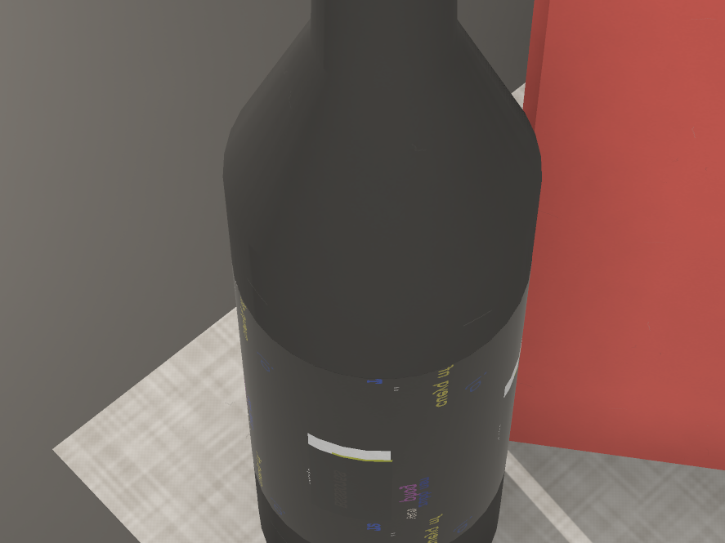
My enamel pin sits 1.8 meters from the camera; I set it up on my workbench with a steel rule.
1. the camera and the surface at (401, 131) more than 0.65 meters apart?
no
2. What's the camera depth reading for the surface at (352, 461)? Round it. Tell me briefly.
I'd estimate 0.54 meters.
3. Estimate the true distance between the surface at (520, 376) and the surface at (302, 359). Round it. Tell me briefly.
Around 0.13 meters, point to point.
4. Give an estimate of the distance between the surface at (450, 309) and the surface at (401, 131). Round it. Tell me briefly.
Approximately 0.05 meters.
